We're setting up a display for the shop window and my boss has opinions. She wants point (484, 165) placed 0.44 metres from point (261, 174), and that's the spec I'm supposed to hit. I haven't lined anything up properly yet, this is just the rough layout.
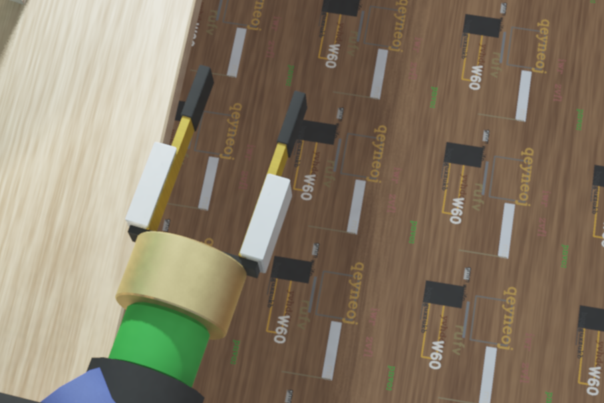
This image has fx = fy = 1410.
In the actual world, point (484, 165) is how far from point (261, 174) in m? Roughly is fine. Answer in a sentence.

The distance from point (484, 165) to point (261, 174) is 0.33 metres.

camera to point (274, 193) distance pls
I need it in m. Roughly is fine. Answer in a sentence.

Relative to the camera, point (274, 193) sits at a depth of 0.93 metres.

